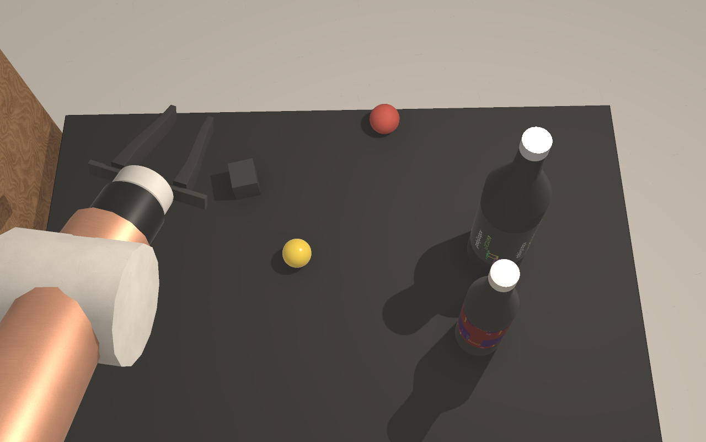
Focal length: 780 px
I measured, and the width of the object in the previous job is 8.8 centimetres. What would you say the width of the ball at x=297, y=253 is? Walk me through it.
Depth ≈ 102.4 cm
Opposite edges: (286, 243), (307, 263)
Span in the image = √((307 - 286)² + (263 - 243)²) = 29 px
Real span = depth · span in the image / focal length = 102.4 · 29 / 780 = 3.8 cm
